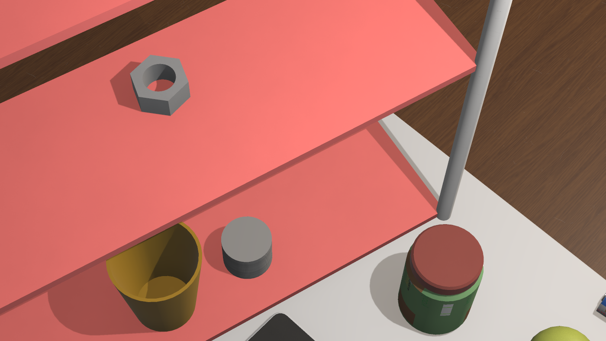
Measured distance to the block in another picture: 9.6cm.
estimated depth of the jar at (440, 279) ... 92.4cm
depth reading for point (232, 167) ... 80.1cm
